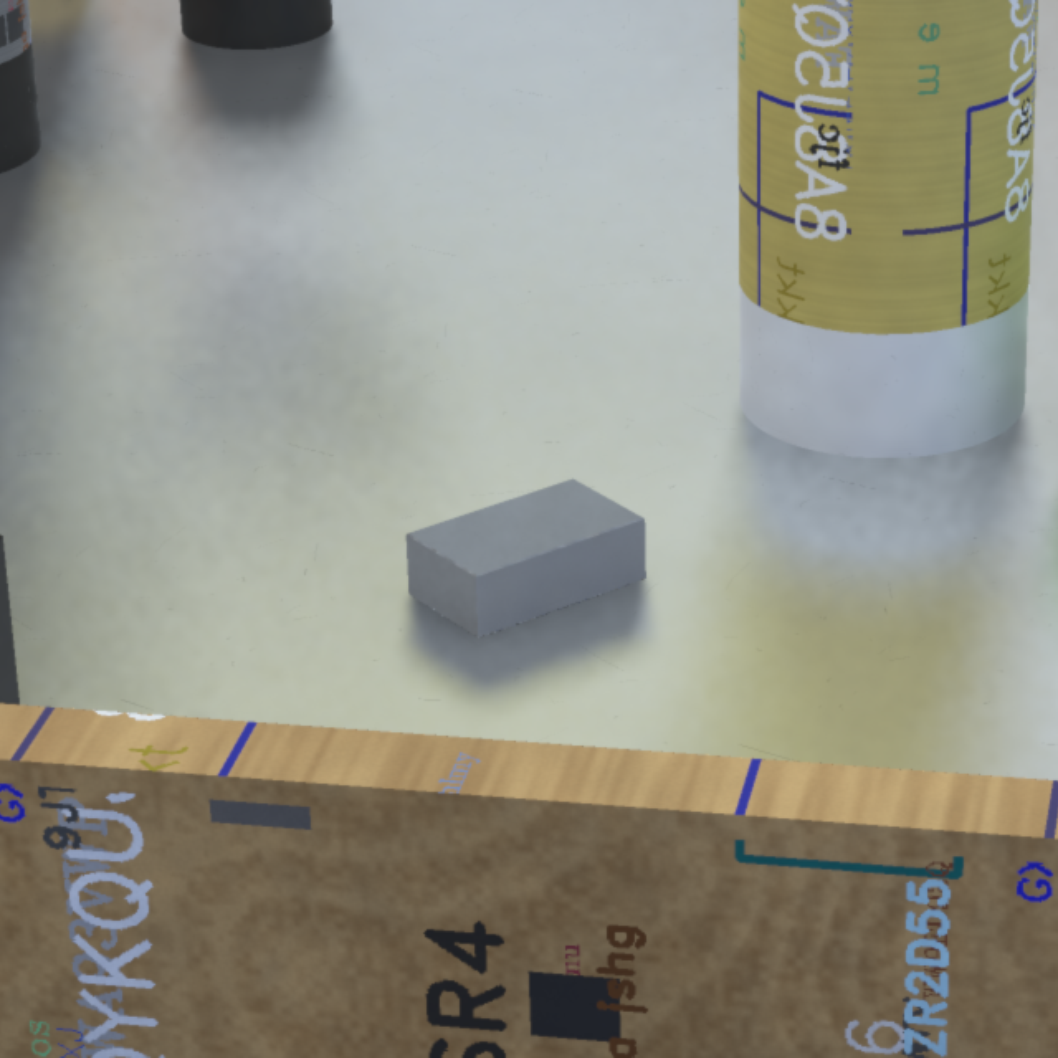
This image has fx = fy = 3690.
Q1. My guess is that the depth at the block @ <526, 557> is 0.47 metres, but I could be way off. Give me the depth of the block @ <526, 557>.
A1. approx. 0.995 metres

